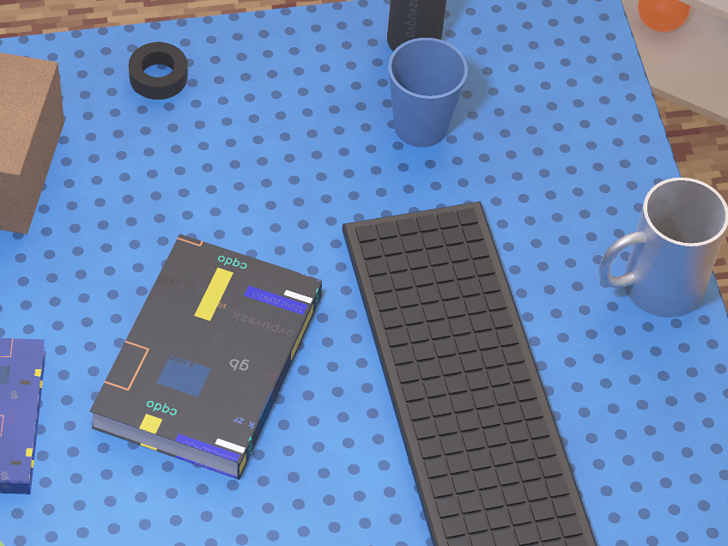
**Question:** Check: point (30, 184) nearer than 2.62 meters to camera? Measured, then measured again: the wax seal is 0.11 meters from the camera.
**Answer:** yes

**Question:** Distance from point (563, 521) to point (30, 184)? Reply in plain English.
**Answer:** The direct distance between point (30, 184) and point (563, 521) works out to 0.56 meters.

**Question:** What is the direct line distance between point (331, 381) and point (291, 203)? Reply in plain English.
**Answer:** Measured point to point, point (331, 381) and point (291, 203) are 0.19 meters apart.

